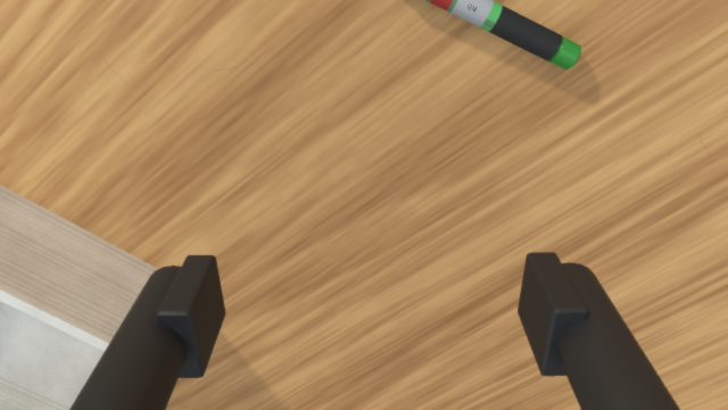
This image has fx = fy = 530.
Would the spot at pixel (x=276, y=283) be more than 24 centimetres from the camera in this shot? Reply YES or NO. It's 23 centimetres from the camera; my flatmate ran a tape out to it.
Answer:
NO
